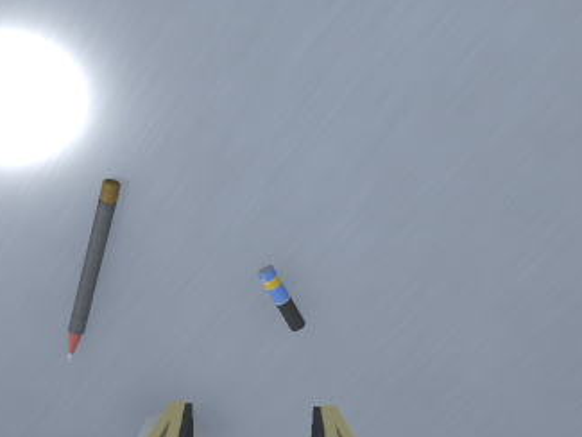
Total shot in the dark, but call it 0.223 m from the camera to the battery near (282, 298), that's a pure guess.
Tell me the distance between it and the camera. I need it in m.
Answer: 0.309 m
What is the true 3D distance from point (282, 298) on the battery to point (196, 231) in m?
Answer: 0.066 m
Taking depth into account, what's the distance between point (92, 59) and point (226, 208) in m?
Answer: 0.112 m
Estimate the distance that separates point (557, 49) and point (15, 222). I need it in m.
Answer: 0.323 m
